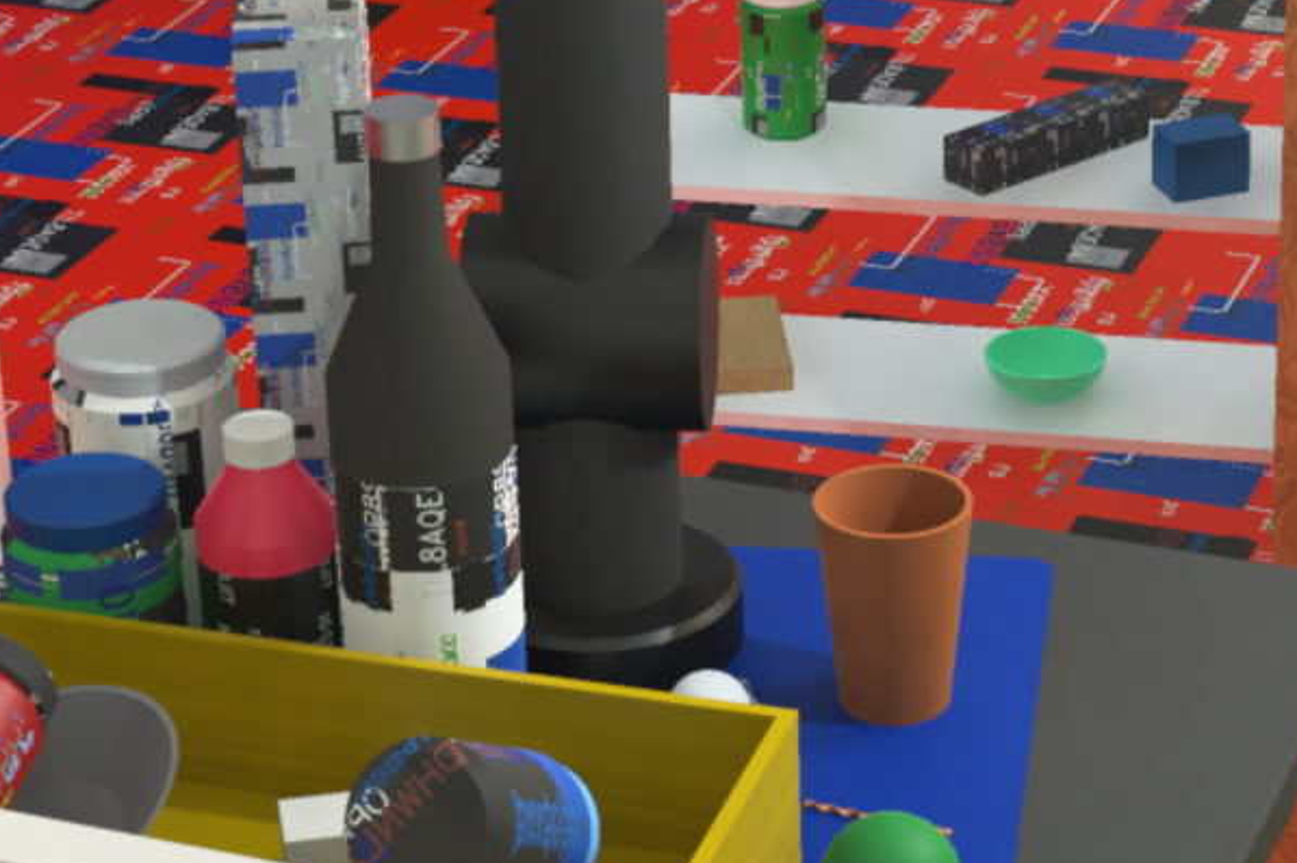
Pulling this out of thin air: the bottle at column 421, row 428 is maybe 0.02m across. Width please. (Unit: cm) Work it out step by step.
Distance from the camera ≈ 169.6 cm
Edges: (325, 391), (509, 381)
Span in pixels = sqrt((509 - 325)^2 + (391 - 381)^2) = 184 px
Focal length ≈ 4190 px
True span = distance from the camera * span in pixels / focal length = 169.6 * 184 / 4190 = 7.4 cm
